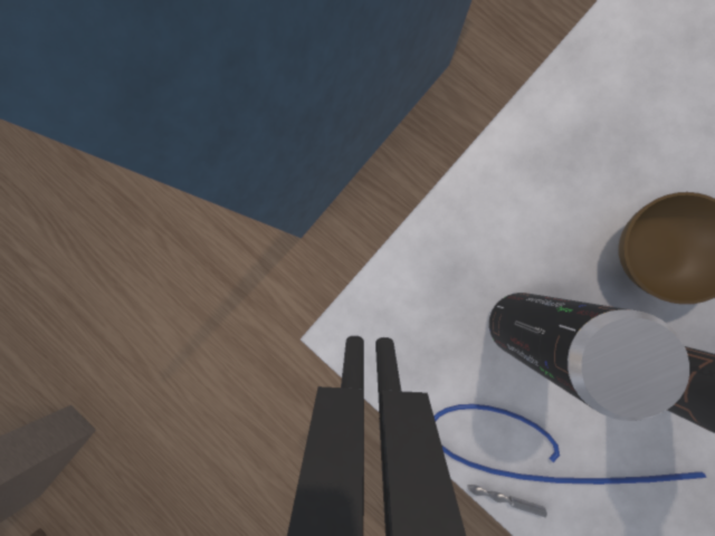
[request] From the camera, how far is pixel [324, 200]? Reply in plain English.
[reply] Pixel [324, 200] has a depth from the camera of 1.085 metres.
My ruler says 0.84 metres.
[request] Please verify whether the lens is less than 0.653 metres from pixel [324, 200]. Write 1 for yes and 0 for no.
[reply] 0
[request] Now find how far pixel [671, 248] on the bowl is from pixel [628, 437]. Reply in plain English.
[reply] From pixel [671, 248] on the bowl to pixel [628, 437] it is 0.151 metres.
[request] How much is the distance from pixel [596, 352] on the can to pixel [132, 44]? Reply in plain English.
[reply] The distance from pixel [596, 352] on the can to pixel [132, 44] is 0.387 metres.
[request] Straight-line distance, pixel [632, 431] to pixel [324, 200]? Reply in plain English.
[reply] The vector from pixel [632, 431] to pixel [324, 200] has a length of 0.796 metres.
